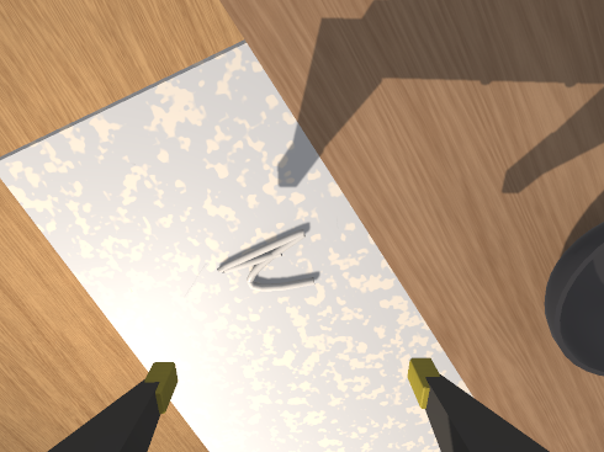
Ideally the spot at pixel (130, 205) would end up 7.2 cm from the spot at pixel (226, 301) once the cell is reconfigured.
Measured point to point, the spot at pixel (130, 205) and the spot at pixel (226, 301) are 8.3 cm apart.
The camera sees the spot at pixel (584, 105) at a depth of 16.5 cm.
